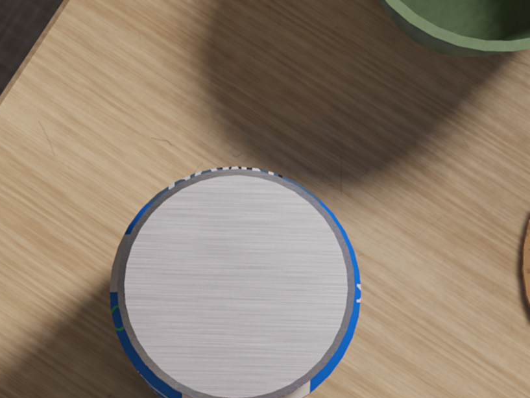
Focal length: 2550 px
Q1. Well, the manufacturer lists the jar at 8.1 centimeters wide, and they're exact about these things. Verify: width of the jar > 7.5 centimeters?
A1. Yes.

